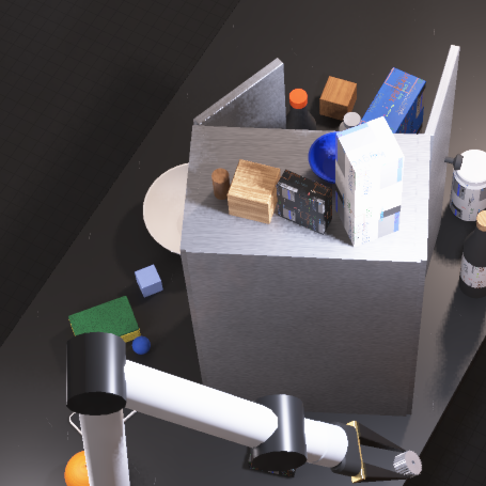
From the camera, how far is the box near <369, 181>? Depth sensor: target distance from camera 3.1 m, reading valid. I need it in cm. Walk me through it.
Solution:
Depth ≈ 310.0 cm (as stated)
No estimate is needed, so the answer is 310.0 cm.
